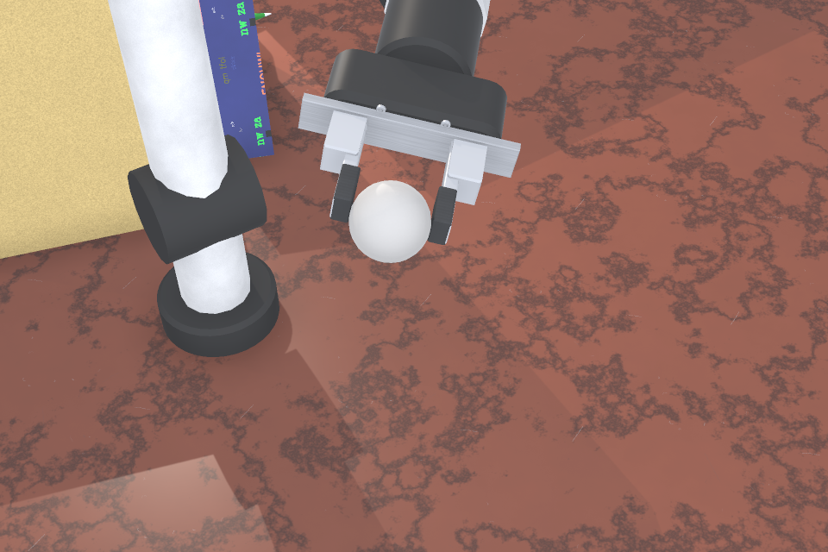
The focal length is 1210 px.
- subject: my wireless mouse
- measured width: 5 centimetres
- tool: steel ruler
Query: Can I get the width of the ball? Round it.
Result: ~4 centimetres
